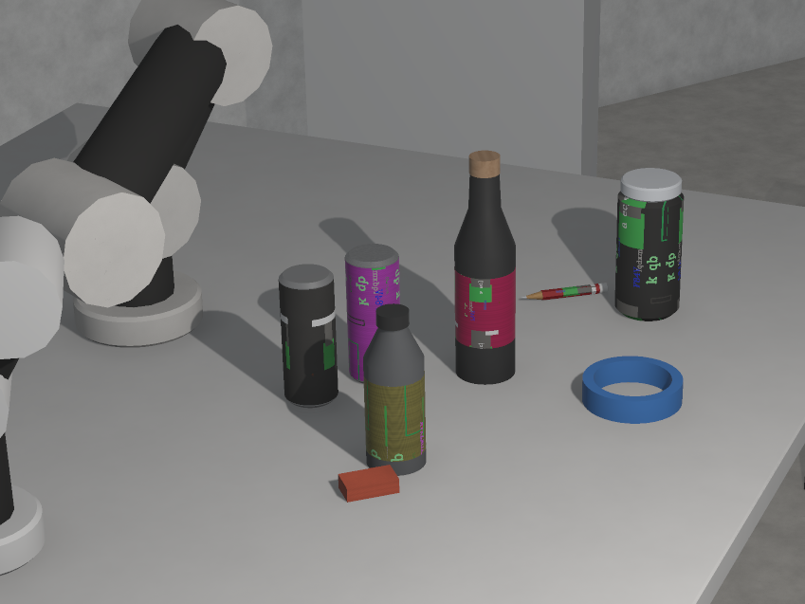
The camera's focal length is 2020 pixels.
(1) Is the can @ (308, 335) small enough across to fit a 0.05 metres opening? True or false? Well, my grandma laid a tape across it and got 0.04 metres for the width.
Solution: True.
